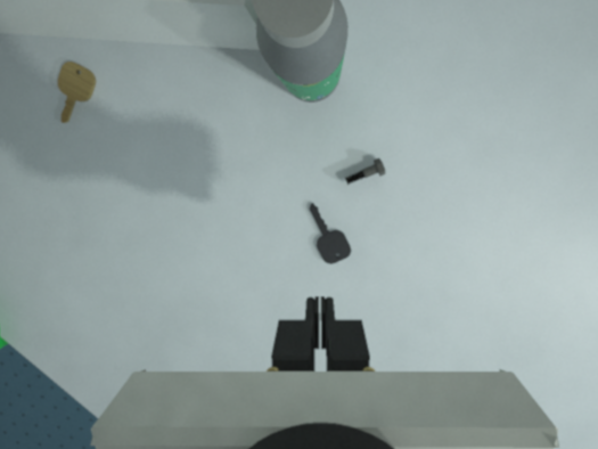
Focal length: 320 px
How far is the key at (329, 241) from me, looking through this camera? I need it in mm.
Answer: 275 mm
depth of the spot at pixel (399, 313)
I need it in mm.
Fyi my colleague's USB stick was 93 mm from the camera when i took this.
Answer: 291 mm
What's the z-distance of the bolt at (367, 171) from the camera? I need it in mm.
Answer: 251 mm
